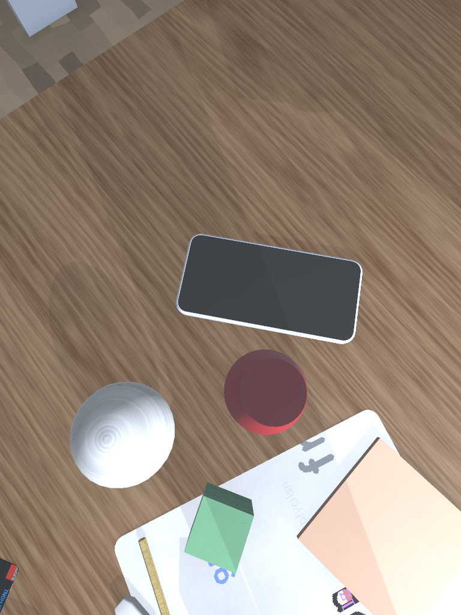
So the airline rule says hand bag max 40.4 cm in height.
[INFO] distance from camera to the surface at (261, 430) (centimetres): 19.3
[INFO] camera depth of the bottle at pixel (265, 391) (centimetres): 16.4
